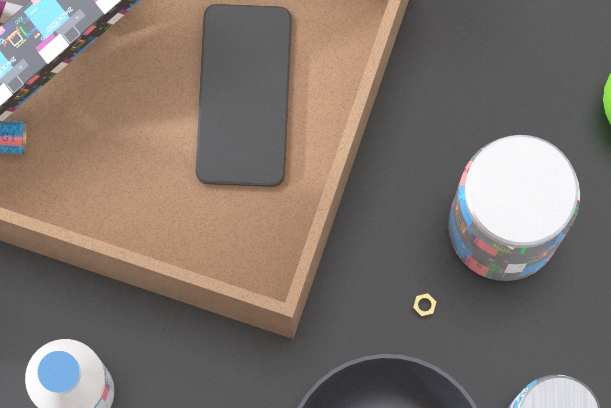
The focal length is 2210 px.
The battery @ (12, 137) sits 1.71 m from the camera.
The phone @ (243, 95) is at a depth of 1.74 m.
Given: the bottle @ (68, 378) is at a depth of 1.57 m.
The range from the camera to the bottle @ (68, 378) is 1.57 m.
